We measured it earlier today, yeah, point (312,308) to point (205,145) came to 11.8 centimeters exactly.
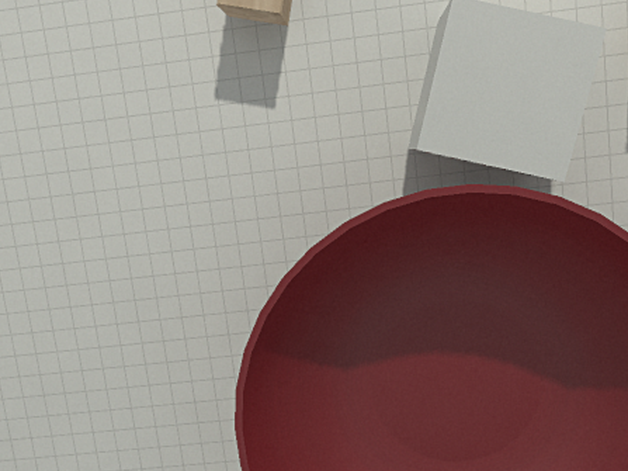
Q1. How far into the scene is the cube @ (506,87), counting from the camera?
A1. About 33 centimeters.

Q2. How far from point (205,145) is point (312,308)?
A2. 11.8 centimeters.

